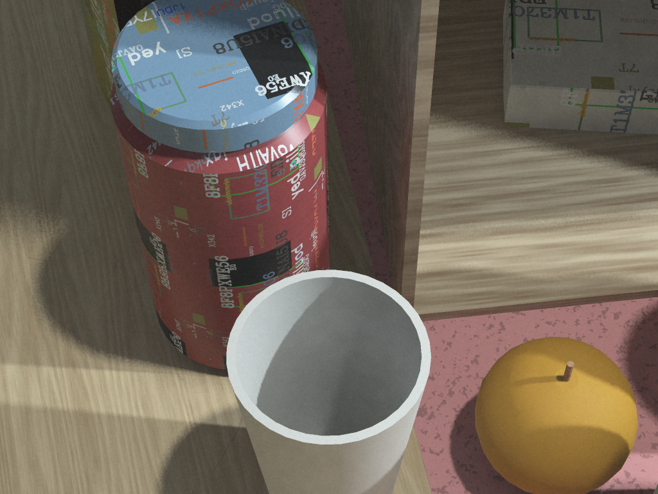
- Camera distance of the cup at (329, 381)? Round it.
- ~0.45m.
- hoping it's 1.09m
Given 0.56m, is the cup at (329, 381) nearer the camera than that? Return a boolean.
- True
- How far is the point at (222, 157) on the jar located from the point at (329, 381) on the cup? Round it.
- ~0.1m.
